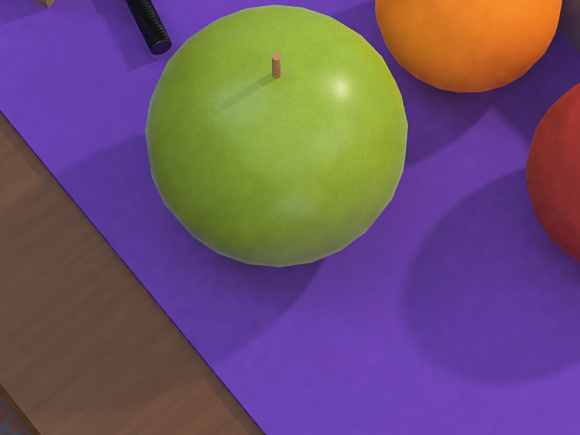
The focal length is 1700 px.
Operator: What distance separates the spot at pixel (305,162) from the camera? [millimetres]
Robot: 480 mm
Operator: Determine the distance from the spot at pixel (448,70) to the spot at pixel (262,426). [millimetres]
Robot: 125 mm
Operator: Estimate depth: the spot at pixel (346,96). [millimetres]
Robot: 486 mm
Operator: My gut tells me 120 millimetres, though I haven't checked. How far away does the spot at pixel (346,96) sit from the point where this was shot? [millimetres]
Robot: 486 mm
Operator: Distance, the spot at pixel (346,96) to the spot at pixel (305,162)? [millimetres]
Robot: 23 mm
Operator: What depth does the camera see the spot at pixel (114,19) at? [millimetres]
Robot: 578 mm
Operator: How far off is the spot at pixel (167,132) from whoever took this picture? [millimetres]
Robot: 493 mm
